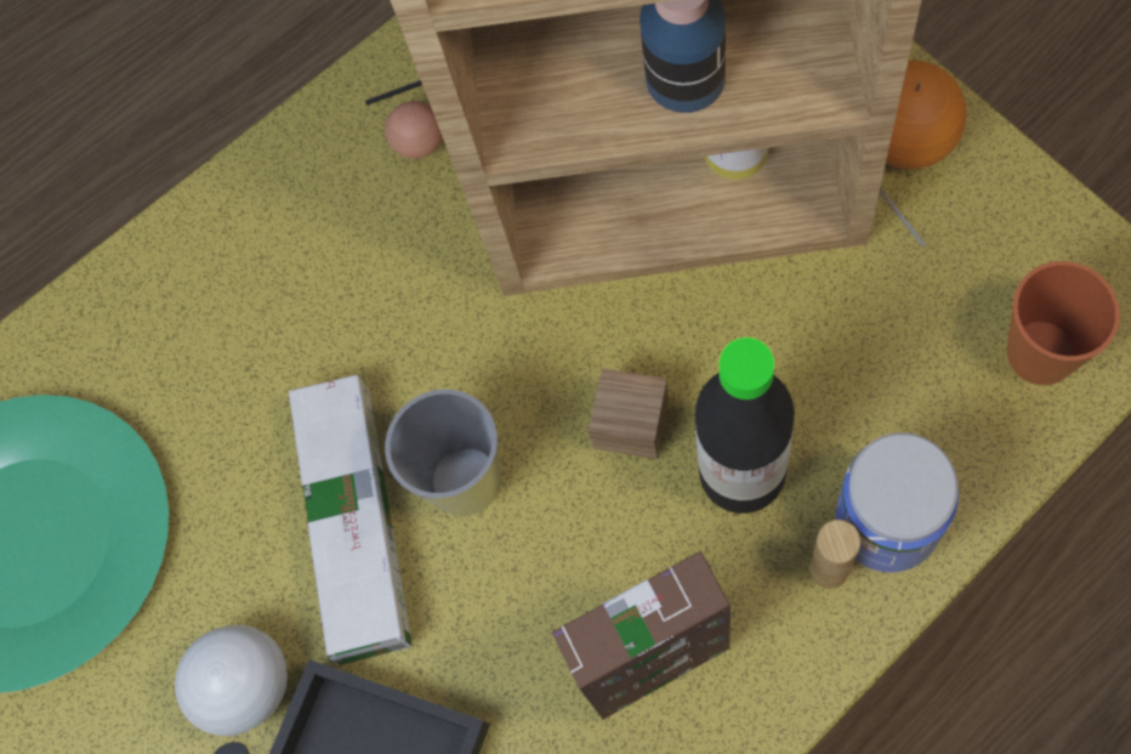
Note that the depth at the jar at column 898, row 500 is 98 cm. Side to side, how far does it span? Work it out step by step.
Depth ≈ 98.0 cm (your figure)
Edges: (842, 484), (951, 520)
Size in the image = √((951 - 842)² + (520 - 484)²) = 115 px
Focal length ≈ 1490 px
Physical size = depth × size in the image / focal length = 98.0 × 115 / 1490 = 7.6 cm
